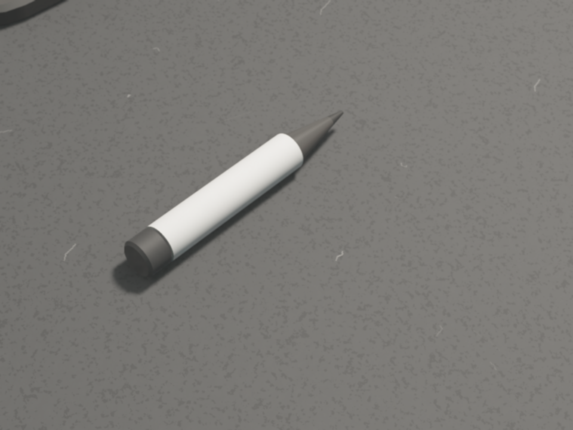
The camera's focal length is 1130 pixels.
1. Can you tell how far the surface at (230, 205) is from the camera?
Roughly 0.367 meters.
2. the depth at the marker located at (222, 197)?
Roughly 0.365 meters.
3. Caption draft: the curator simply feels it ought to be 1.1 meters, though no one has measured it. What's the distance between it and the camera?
Roughly 0.365 meters.
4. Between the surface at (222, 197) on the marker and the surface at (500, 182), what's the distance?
Roughly 0.101 meters.
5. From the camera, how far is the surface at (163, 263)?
Roughly 0.354 meters.
